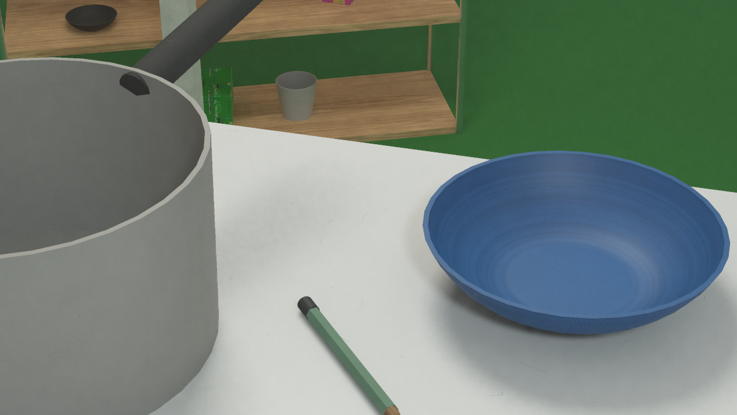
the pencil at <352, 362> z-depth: 69.8 centimetres
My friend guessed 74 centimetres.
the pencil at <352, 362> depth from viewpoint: 69.8 centimetres
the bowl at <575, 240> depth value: 80.1 centimetres
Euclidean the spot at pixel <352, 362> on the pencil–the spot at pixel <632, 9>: 274.1 centimetres
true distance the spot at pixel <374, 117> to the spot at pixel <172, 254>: 217.6 centimetres
